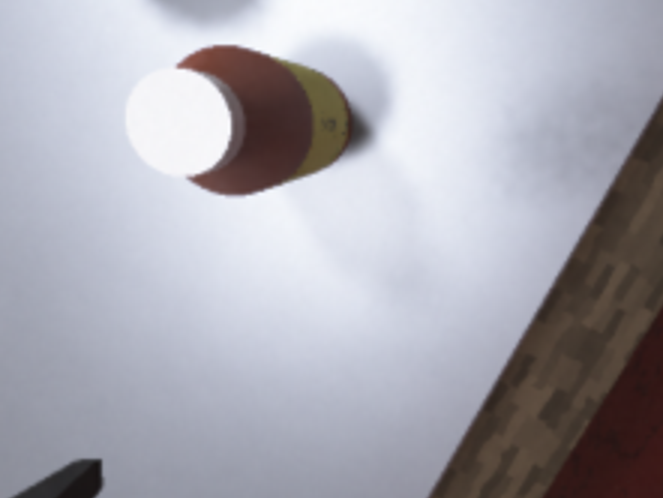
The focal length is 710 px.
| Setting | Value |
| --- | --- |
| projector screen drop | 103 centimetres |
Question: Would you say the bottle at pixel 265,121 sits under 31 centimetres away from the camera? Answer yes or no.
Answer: yes

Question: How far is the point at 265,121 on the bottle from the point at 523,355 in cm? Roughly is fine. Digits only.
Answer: 94

